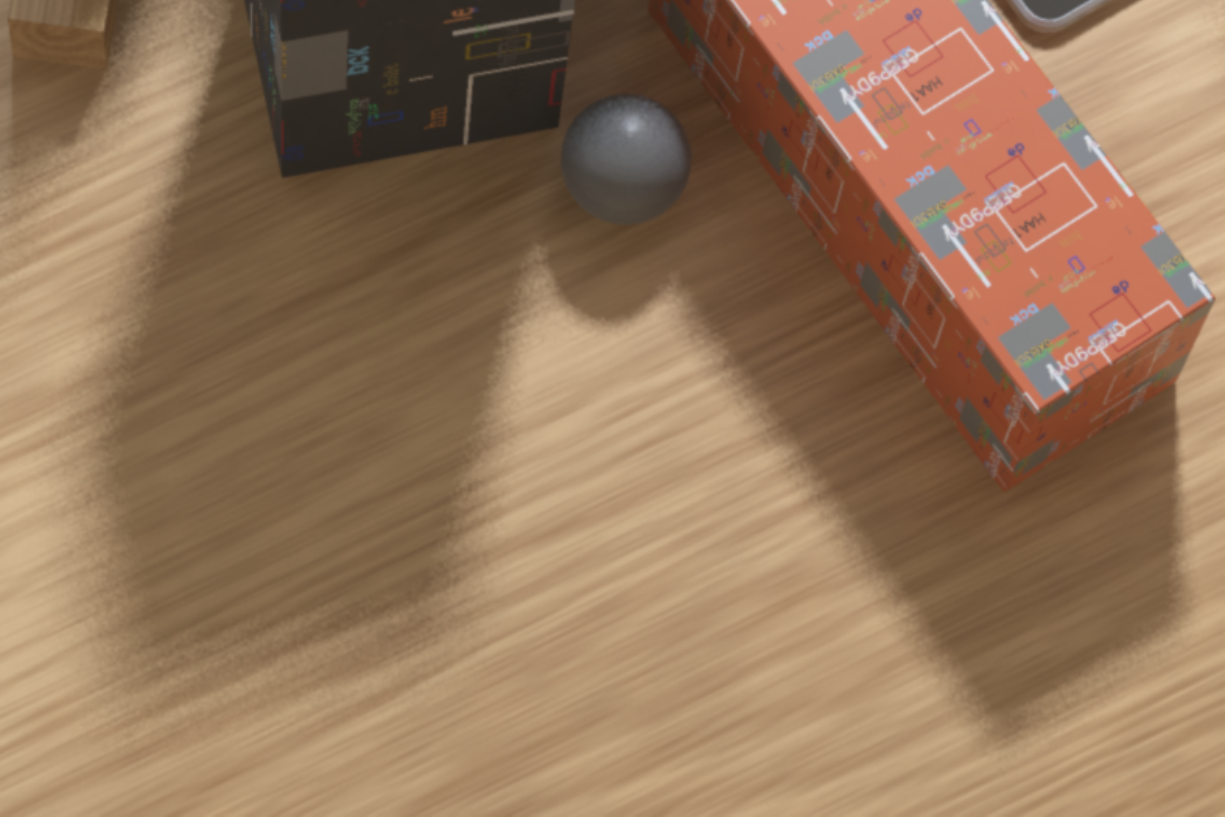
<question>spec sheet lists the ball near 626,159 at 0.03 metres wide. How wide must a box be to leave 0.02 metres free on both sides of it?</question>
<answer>0.07 metres.</answer>
